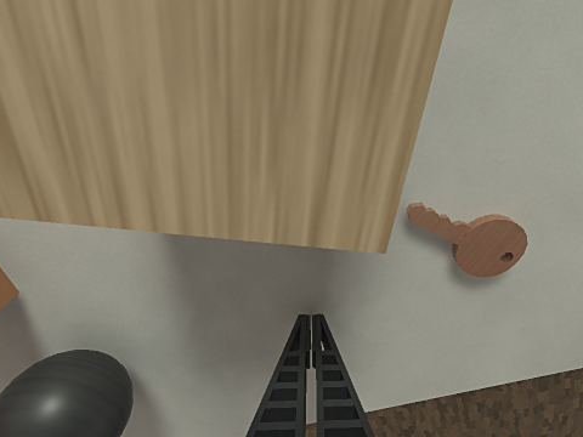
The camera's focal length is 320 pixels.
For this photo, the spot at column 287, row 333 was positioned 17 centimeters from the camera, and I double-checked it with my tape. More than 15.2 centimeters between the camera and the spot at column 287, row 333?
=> yes
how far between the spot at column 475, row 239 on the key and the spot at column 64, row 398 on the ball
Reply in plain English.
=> 18.8 centimeters
